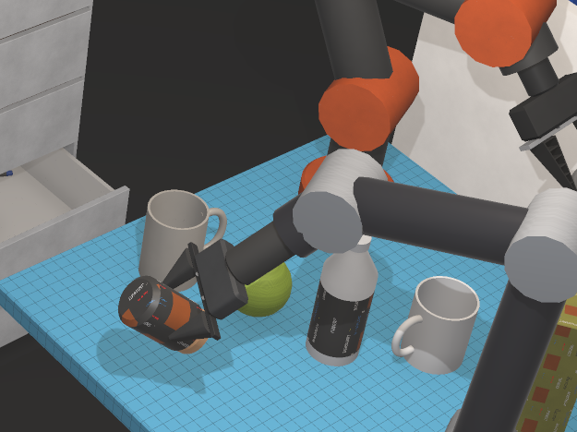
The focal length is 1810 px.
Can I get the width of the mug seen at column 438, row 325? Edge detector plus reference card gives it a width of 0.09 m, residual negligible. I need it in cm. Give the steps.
Physical size = 9.0 cm (from the question)
Answer: 9.0 cm
